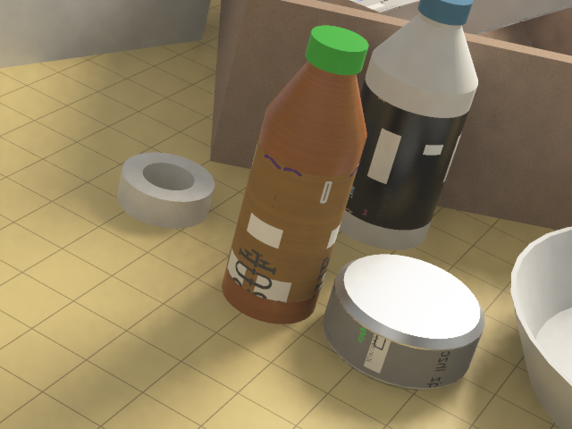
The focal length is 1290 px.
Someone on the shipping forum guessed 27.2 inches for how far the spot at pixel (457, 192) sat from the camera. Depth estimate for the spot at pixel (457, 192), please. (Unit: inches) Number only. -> 34
